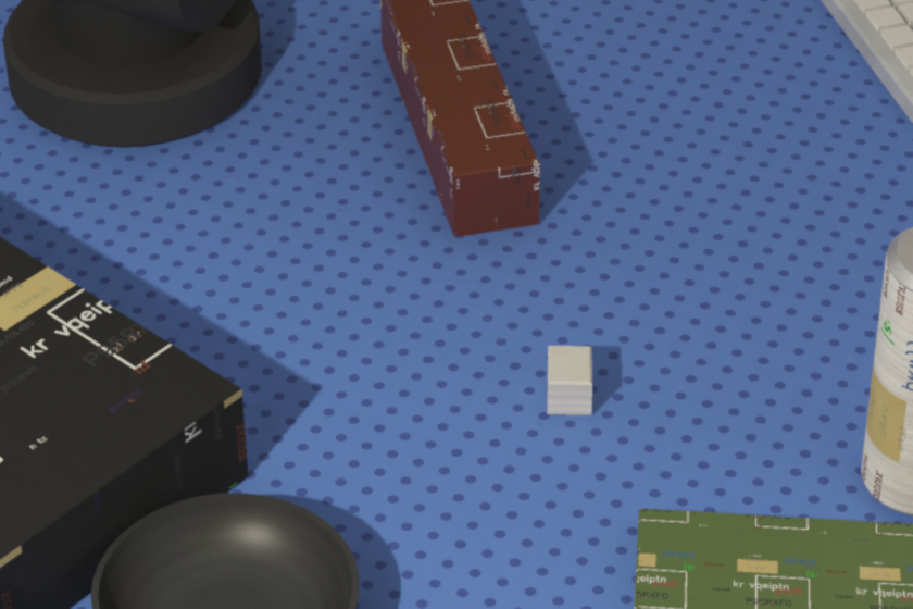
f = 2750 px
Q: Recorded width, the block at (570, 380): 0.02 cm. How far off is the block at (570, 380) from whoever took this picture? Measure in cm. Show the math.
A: 0.02 cm can't be right, so I'll go by the picture.
Real size ≈ 2.0 cm
Opposite edges: (548, 380), (591, 380)
Size in the image = 591 - 548 = 43 px
Distance from the camera = focal length · real size / size in the image = 2750 · 2.0 / 43 = 127.9 cm
